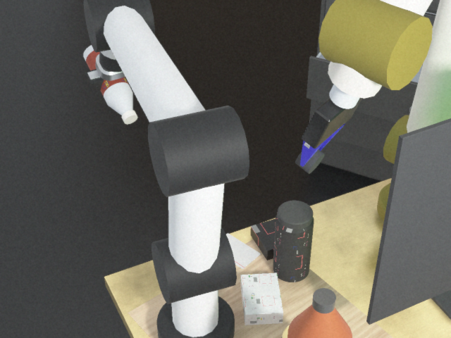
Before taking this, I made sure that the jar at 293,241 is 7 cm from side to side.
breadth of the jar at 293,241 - 7 cm
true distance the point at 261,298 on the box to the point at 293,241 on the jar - 12 cm
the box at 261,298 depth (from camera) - 142 cm
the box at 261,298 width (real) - 7 cm
